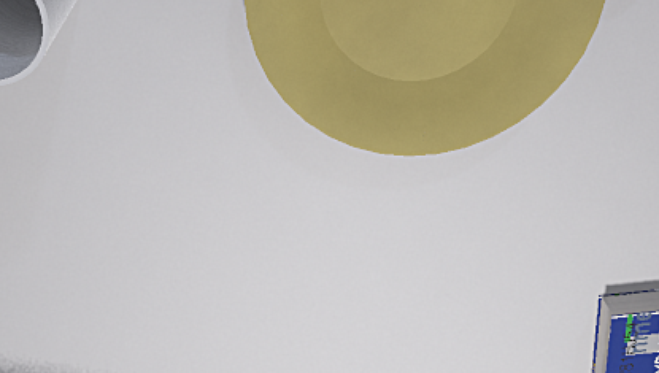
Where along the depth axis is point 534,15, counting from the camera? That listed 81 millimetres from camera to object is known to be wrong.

Roughly 425 millimetres.

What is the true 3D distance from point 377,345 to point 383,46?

Roughly 254 millimetres.

